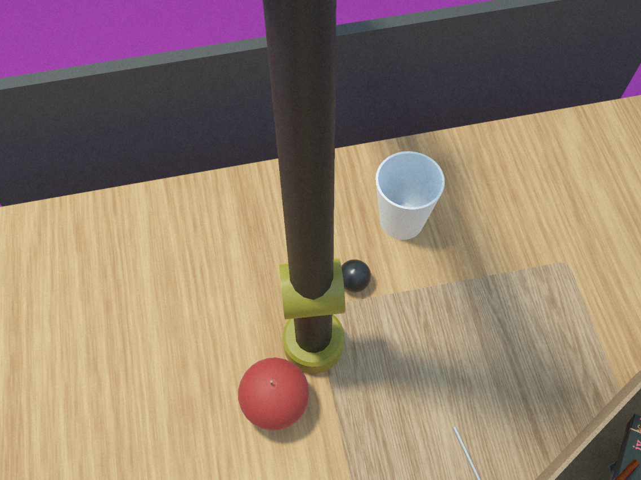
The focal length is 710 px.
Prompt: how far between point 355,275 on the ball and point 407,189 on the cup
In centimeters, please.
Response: 15.2

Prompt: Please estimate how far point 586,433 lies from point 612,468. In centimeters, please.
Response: 6.6

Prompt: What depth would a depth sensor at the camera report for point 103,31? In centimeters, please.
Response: 228.5

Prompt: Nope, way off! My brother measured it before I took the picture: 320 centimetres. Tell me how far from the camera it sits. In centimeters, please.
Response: 320

